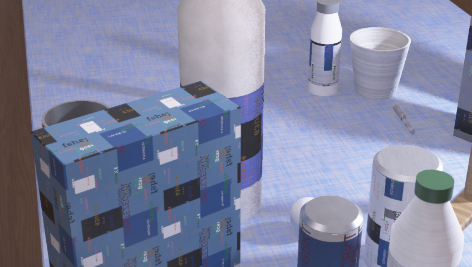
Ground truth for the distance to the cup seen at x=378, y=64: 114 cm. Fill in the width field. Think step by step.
Distance from the camera ~ 114.0 cm (as stated)
Endpoints: (352, 63), (404, 63)
Apparent size = 404 - 352 = 52 px
Focal length ~ 820 px
True size = distance from the camera * apparent size / focal length = 114.0 * 52 / 820 = 7.2 cm
